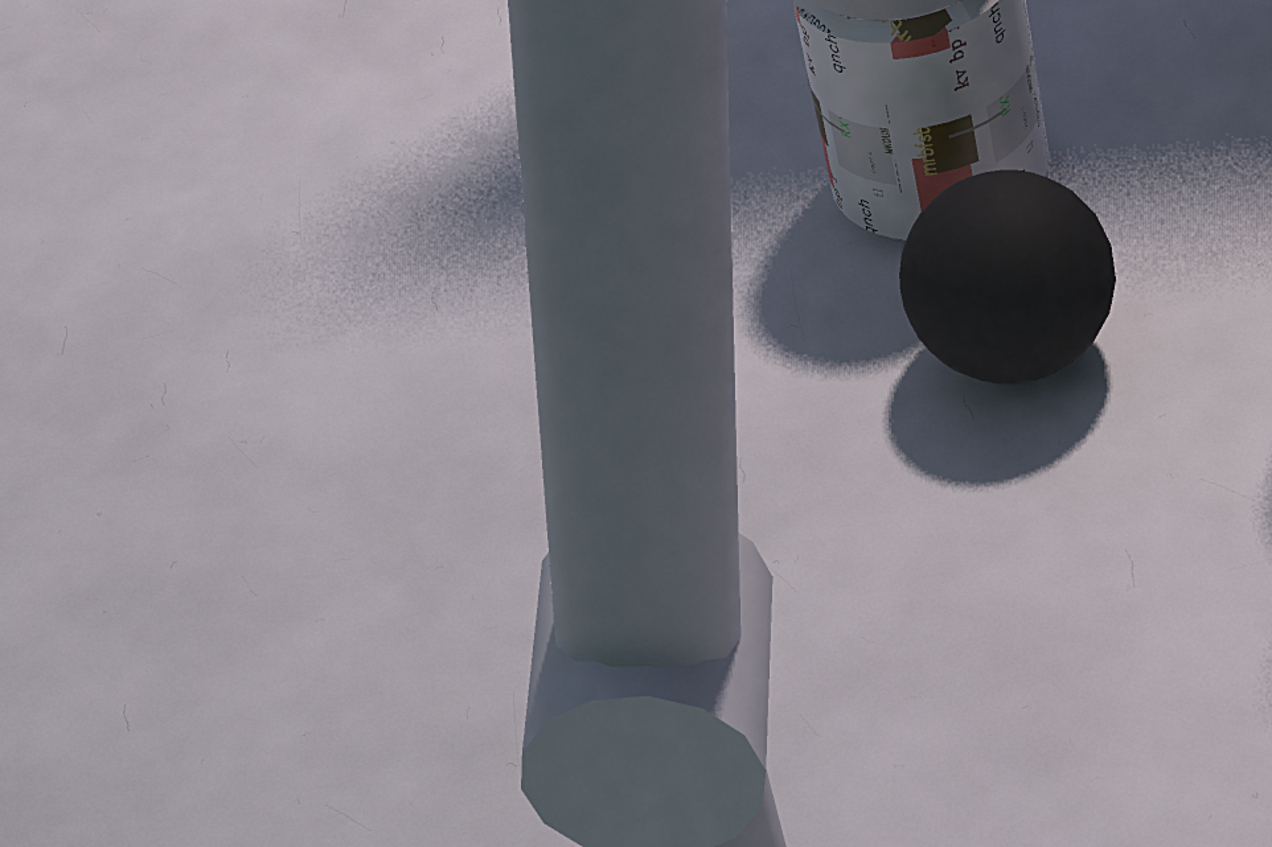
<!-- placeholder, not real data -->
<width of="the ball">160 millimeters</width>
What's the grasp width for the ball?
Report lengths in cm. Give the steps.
Distance ≈ 107.3 cm
Edge pixels: (932, 352), (1082, 202)
Apparent size = sqrt((1082 - 932)^2 + (352 - 202)^2) = 212 px
Focal length ≈ 3490 px
Actual size = distance * apparent size / focal length = 107.3 * 212 / 3490 = 6.5 cm
